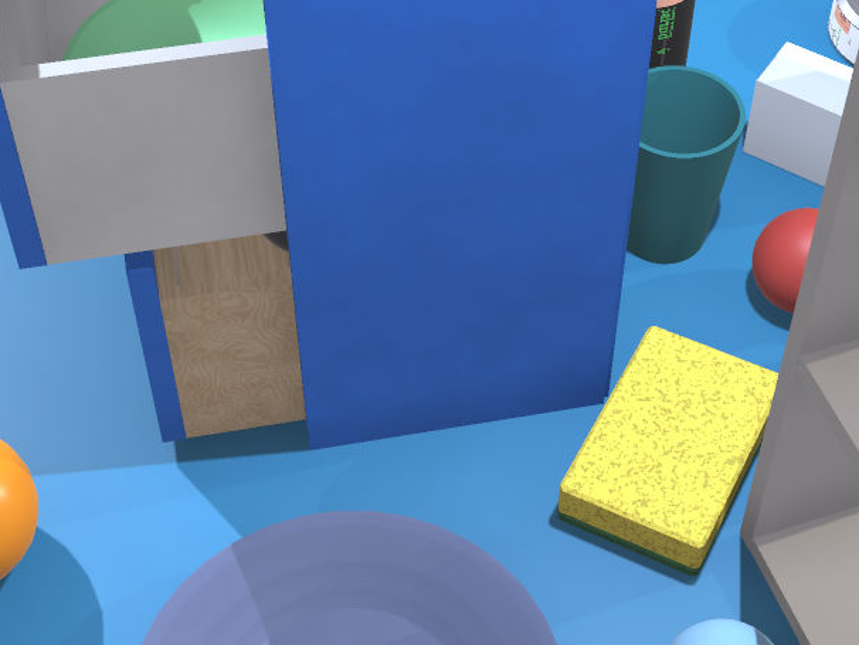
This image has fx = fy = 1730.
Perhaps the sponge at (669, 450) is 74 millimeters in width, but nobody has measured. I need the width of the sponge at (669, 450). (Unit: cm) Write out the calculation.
Distance from the camera ≈ 84.3 cm
Opposite edges: (600, 413), (742, 482)
Apparent size = √((742 - 600)² + (482 - 413)²) = 158 px
Real size = distance from the camera × apparent size / focal length = 84.3 × 158 / 1730 = 7.7 cm
